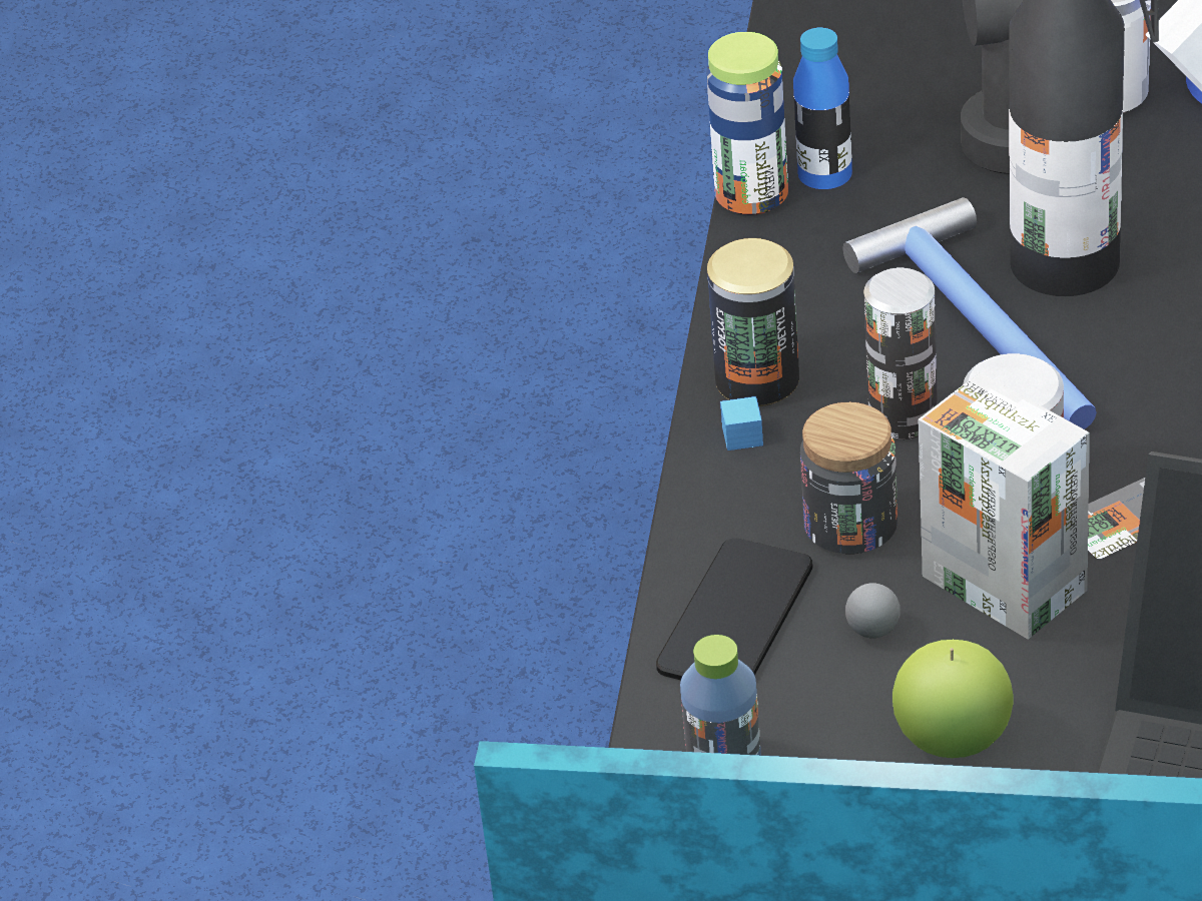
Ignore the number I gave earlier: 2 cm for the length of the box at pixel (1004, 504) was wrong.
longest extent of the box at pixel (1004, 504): 18 cm
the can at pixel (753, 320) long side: 13 cm
